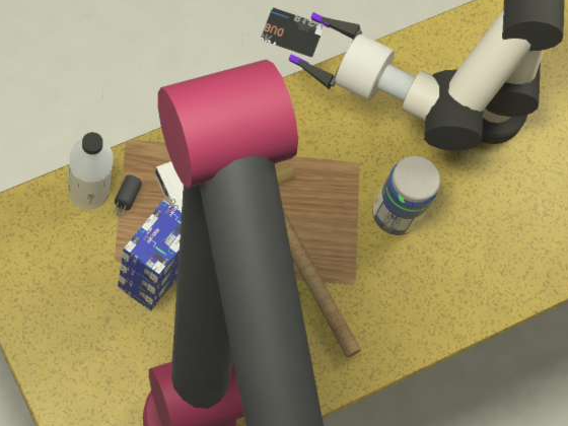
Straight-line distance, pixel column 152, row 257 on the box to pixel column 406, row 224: 0.43 metres.
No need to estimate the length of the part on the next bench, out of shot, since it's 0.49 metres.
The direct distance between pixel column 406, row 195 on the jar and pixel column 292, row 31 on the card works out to 0.31 metres.
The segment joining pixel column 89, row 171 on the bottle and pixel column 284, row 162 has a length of 0.35 metres.
